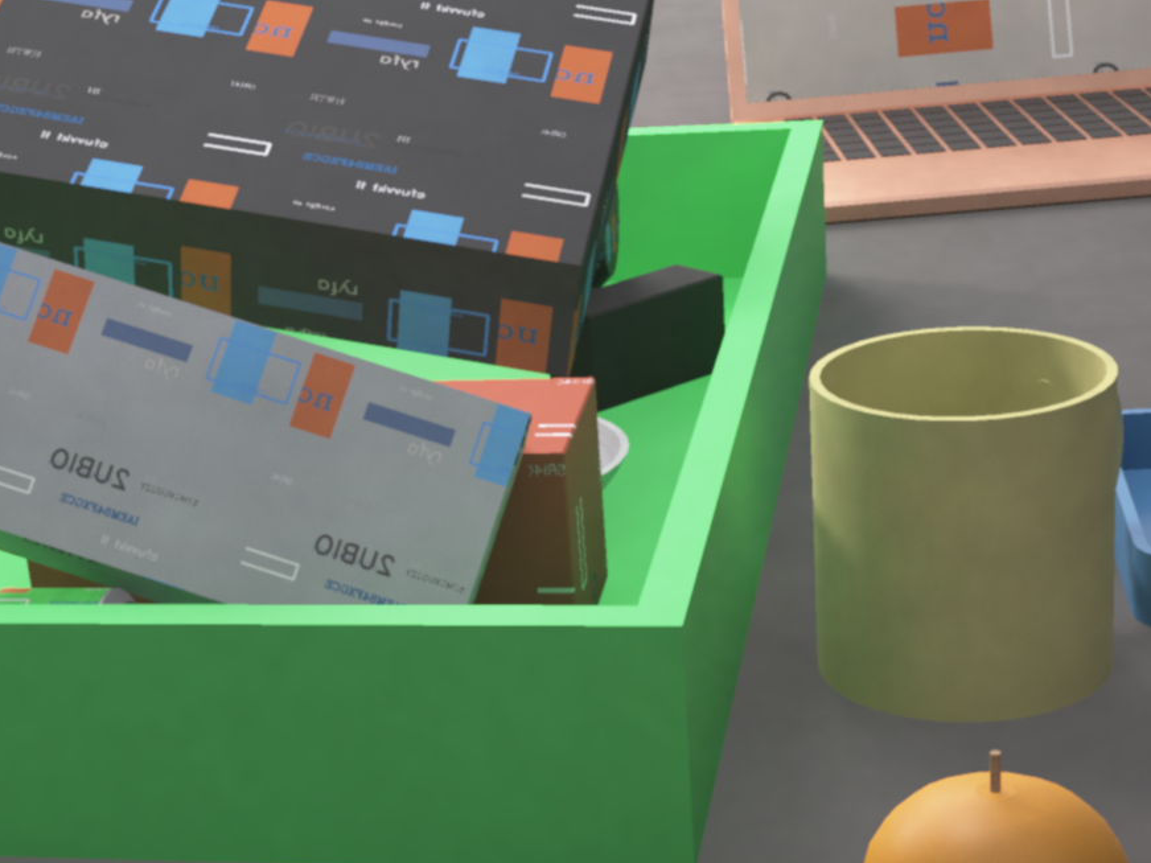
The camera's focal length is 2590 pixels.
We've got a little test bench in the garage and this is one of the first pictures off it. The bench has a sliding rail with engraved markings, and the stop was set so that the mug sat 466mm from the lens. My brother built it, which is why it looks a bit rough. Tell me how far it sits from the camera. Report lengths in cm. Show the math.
Distance from the camera: about 46.6 cm (your figure)
No estimate is needed, so the answer is 46.6 cm.
